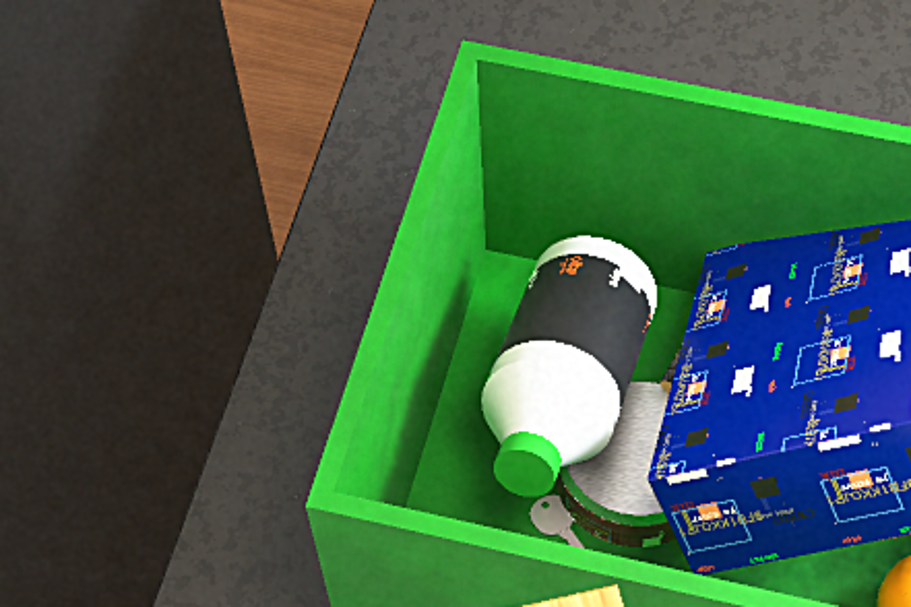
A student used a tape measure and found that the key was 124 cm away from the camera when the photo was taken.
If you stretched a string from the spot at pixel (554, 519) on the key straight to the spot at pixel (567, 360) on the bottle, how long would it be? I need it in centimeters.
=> 14.1
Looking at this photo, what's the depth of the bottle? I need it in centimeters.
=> 113.5
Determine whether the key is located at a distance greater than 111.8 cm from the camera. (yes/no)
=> Yes.
